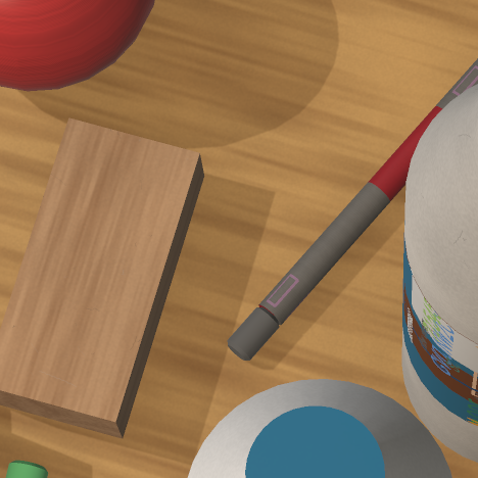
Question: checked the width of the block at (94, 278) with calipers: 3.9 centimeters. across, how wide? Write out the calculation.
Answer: Actual size = 3.9 cm (given)
There's nothing to calculate: the width is 3.9 cm.
